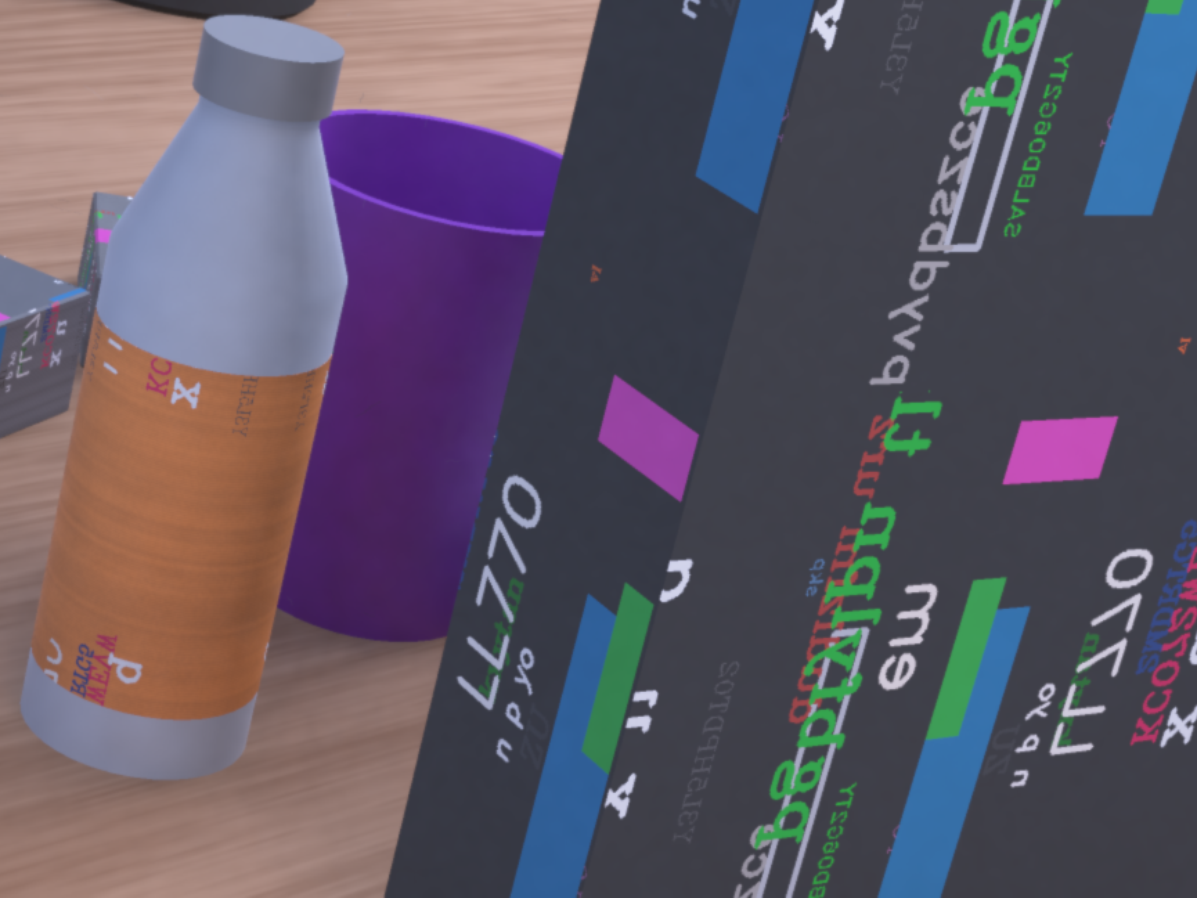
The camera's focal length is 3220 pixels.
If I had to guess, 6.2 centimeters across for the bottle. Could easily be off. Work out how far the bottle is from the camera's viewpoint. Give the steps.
Actual span ≈ 5.1 cm
Edges: (83, 374), (315, 420)
Span in the image = √((315 - 83)² + (420 - 374)²) = 237 px
Depth = focal length · actual span / span in the image = 3220 · 5.1 / 237 = 69.3 cm
